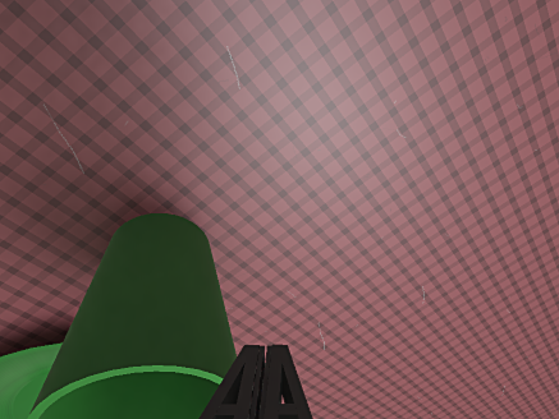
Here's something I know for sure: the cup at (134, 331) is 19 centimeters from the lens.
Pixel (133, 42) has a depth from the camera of 22.7 centimeters.
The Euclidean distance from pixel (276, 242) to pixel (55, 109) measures 16.7 centimeters.
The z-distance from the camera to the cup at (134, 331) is 19 centimeters.
